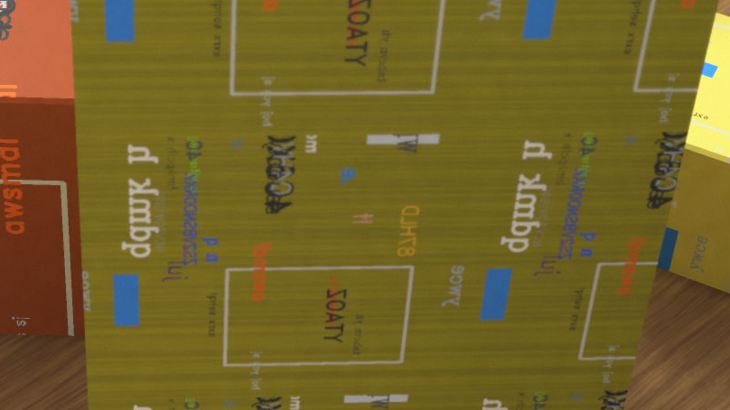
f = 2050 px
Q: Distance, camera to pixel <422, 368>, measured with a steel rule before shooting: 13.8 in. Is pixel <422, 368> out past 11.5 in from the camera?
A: Yes
